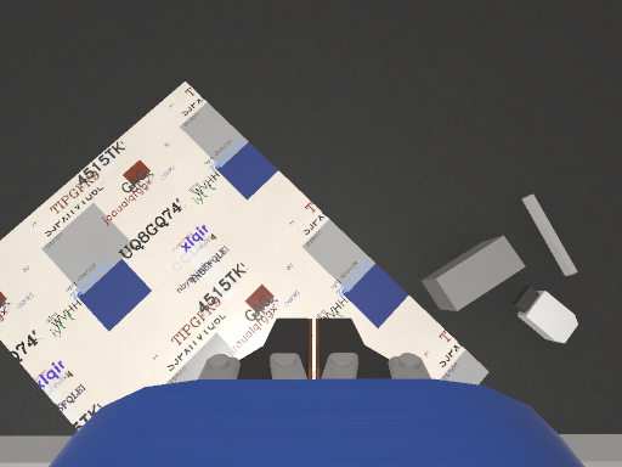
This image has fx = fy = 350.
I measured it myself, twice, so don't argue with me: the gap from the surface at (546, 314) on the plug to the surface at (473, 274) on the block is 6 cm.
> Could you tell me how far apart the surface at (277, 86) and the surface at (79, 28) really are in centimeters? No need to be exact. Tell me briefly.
16 cm
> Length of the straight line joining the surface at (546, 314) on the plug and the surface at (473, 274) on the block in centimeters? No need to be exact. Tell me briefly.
Straight line: 6 cm.
